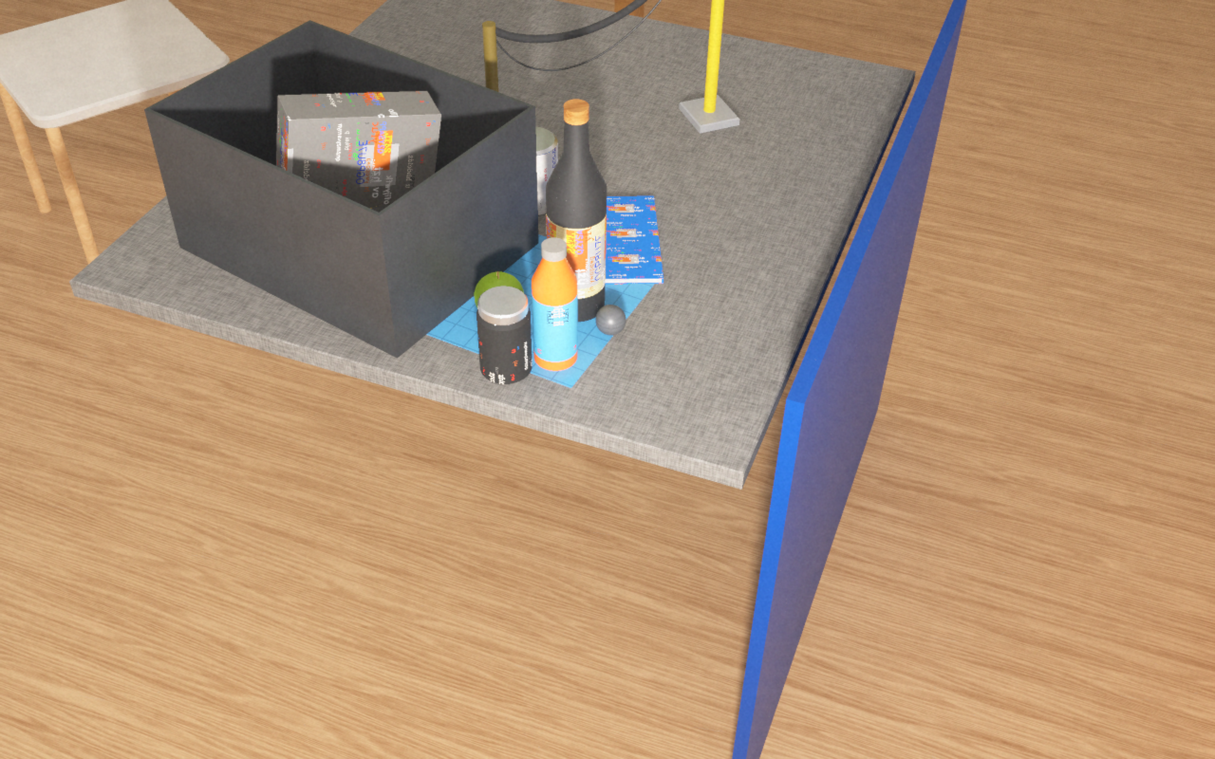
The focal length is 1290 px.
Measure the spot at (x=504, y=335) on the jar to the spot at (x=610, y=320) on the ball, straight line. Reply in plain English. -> About 0.5ft, straight-line.
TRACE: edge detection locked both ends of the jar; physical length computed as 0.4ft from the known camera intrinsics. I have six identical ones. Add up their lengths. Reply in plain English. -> Going by the figure you gave, it's 2.4ft.
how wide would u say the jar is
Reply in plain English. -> 0.2ft
